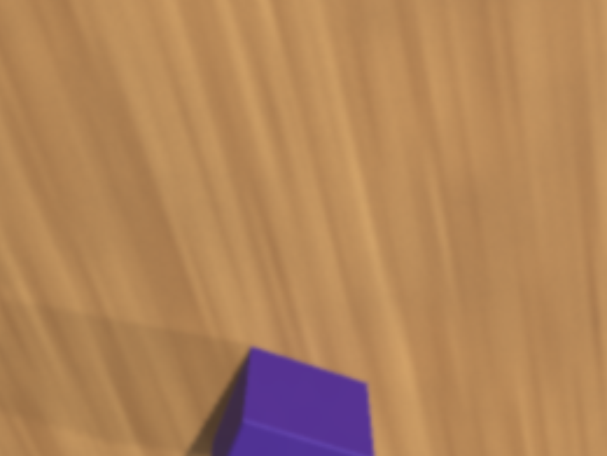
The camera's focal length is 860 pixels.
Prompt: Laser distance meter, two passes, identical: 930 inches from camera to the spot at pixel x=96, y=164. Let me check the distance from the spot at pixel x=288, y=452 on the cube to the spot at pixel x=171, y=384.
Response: 1.5 inches

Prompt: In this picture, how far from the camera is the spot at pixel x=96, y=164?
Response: It looks closer to 6.4 inches, so I'd double-check that 930 inches.

